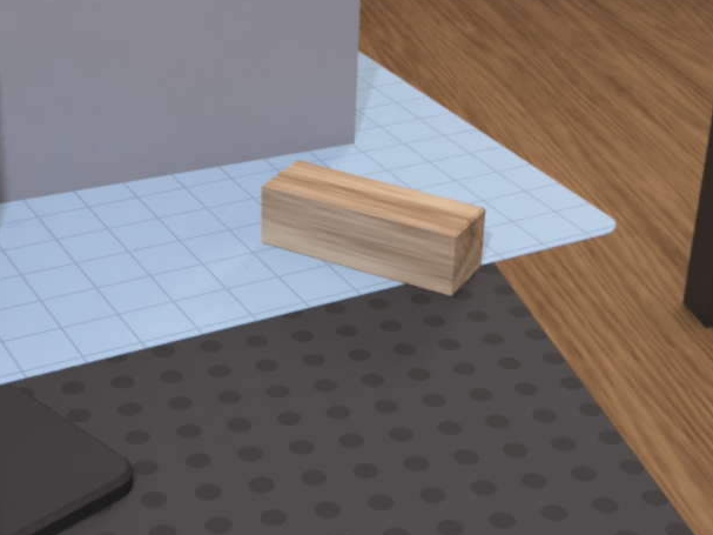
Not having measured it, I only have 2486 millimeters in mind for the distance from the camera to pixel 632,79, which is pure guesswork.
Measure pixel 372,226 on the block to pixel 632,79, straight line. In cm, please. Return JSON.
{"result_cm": 255.8}

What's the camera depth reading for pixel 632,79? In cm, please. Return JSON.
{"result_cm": 308.7}

